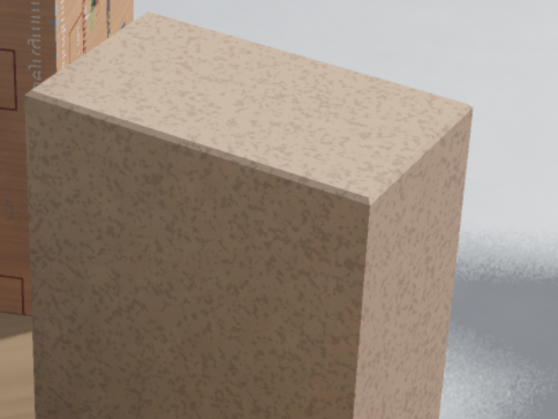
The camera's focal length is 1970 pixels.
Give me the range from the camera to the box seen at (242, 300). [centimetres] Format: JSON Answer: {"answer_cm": 32.5}
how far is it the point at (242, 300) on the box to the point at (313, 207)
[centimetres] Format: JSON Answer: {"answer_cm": 2.5}
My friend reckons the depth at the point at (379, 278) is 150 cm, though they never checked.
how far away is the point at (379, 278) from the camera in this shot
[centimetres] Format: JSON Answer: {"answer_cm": 31.6}
